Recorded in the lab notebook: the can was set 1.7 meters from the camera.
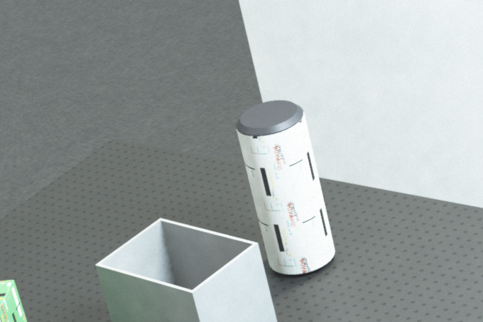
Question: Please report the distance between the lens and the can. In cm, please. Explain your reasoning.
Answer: Depth ≈ 170.0 cm (your figure)
So the depth is 170.0 cm.
